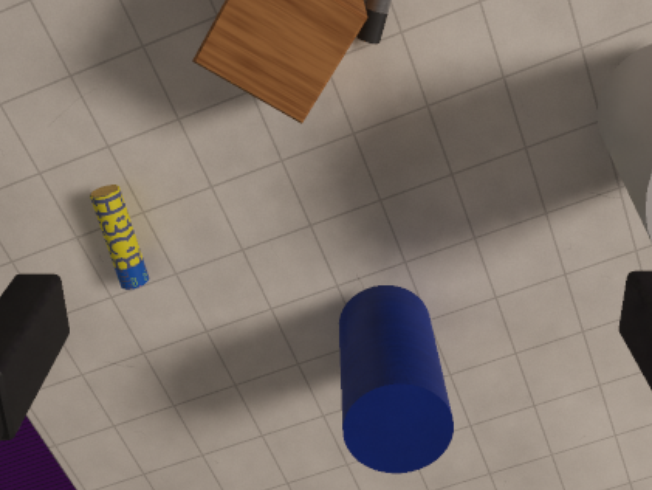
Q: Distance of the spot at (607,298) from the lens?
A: 42.5 cm.
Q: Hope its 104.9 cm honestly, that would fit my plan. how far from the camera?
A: 42.5 cm.
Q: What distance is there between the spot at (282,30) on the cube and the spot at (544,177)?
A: 15.3 cm.
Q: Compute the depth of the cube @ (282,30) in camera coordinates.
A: 31.4 cm.
